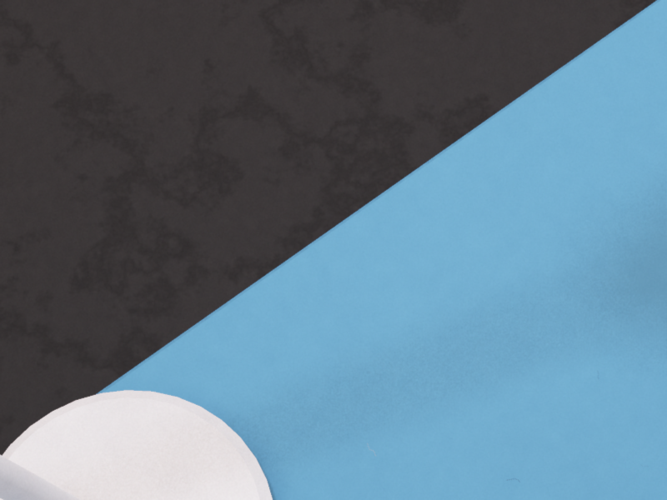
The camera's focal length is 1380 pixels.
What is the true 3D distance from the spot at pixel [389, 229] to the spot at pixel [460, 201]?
1.4 inches

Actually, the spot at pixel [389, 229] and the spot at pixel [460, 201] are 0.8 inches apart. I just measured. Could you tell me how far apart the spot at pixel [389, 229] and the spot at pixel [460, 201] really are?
0.8 inches

